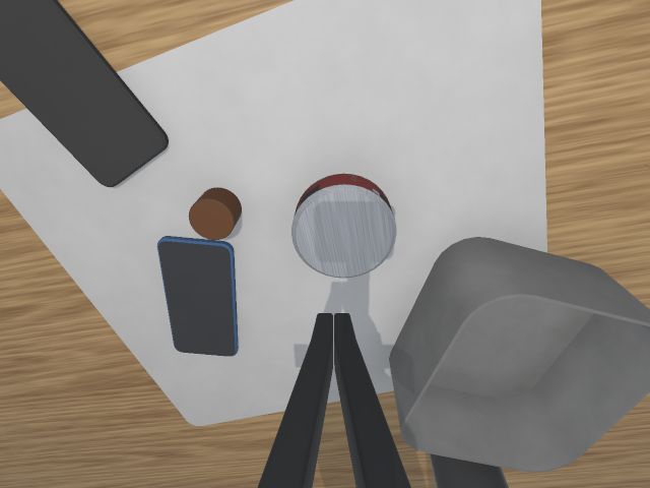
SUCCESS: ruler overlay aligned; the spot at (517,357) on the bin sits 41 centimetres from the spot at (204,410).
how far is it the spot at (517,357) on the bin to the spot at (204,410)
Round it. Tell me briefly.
From the spot at (517,357) on the bin to the spot at (204,410) it is 41 centimetres.
